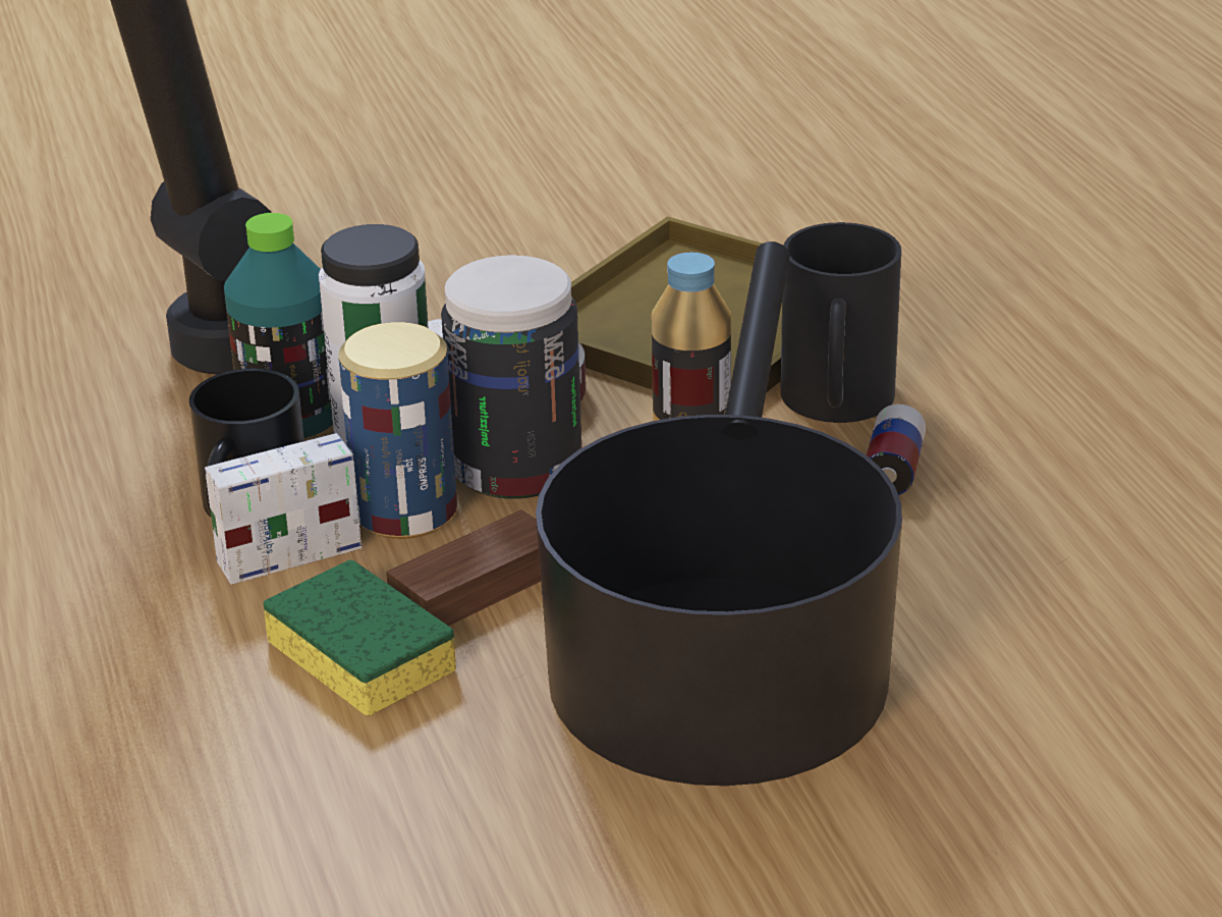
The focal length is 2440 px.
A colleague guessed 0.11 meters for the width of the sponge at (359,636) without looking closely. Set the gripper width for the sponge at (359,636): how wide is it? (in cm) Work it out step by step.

Distance from the camera ≈ 140.2 cm
Opposite edges: (323, 683), (394, 589)
Apparent size = √((394 − 323)² + (683 − 589)²) = 118 px
Actual size = distance from the camera × apparent size / focal length = 140.2 × 118 / 2440 = 6.8 cm
